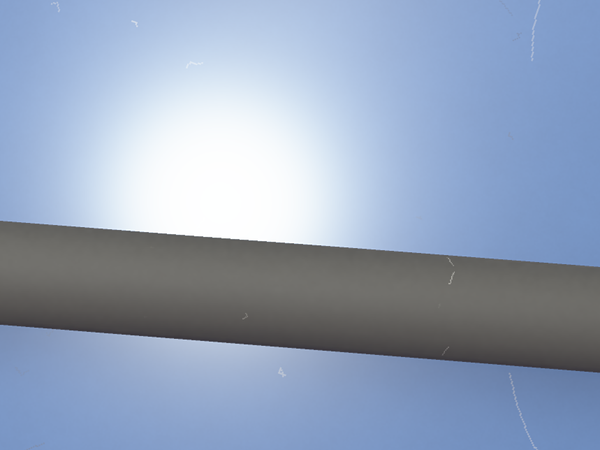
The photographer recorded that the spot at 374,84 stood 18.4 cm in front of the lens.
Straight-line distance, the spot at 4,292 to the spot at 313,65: 7.3 cm.
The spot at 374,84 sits 18.4 cm from the camera.
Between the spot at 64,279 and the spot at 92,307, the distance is 0.7 cm.
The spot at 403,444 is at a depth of 17.6 cm.
